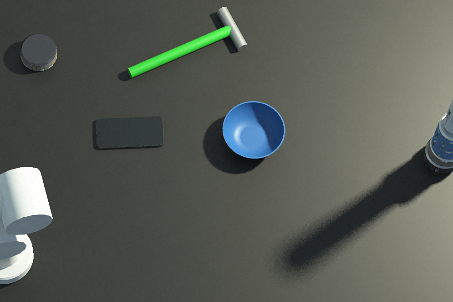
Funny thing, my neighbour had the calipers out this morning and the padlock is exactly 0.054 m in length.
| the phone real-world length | 0.16 m |
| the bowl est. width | 0.14 m |
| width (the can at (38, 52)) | 0.08 m |
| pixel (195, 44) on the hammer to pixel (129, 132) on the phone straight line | 0.26 m |
